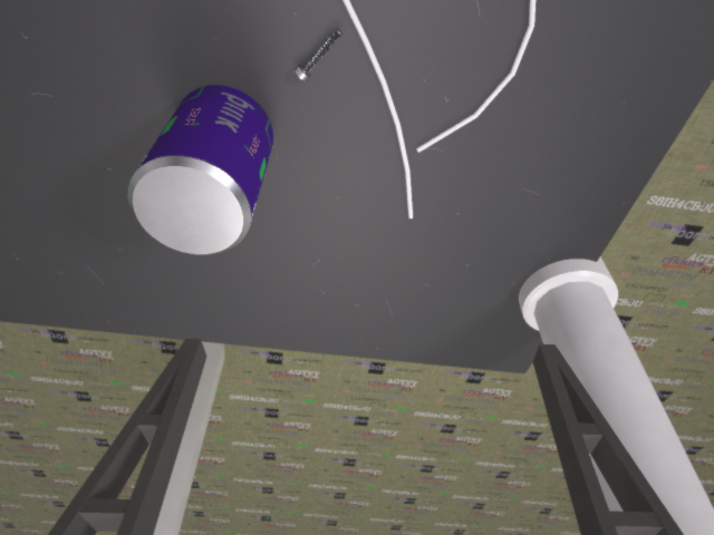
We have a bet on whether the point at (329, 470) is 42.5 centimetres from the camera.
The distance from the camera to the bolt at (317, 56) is 33.4 centimetres.
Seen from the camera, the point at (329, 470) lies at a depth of 244.2 centimetres.
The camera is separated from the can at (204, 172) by 27.9 centimetres.
